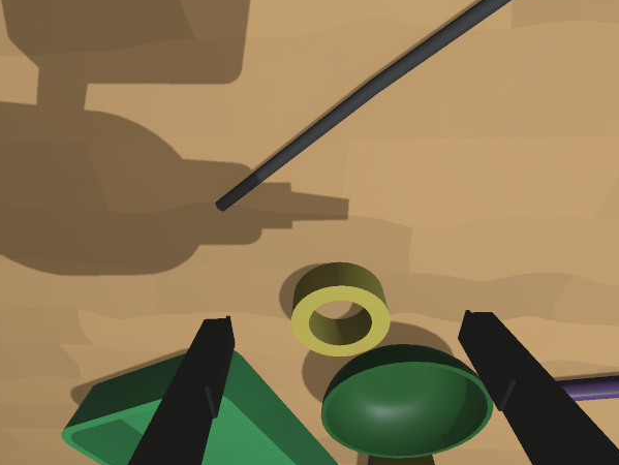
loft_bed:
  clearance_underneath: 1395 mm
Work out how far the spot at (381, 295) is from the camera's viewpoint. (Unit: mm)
156 mm.
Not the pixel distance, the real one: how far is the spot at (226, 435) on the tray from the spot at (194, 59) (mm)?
262 mm.
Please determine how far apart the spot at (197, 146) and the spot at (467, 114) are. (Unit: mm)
111 mm.
